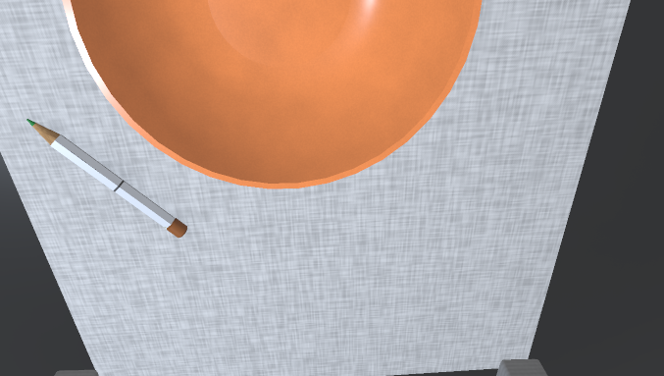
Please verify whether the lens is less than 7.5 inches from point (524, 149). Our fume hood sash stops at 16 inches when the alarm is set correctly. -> No
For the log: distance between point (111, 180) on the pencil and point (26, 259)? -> 3.6 inches
